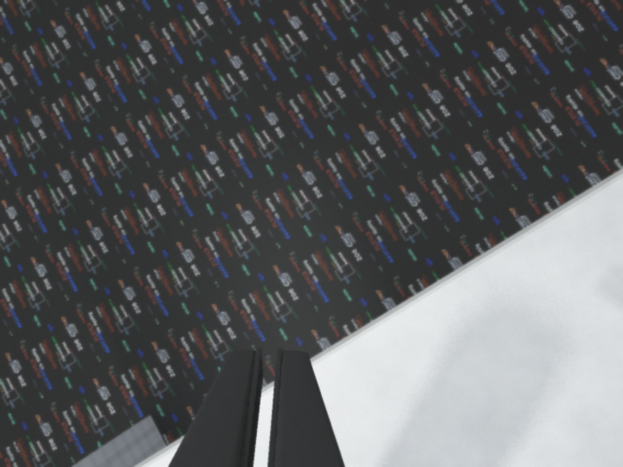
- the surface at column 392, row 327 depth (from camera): 10.9 in
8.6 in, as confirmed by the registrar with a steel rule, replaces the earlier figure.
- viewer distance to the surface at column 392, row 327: 8.6 in
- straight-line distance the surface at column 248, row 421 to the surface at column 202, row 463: 0.4 in
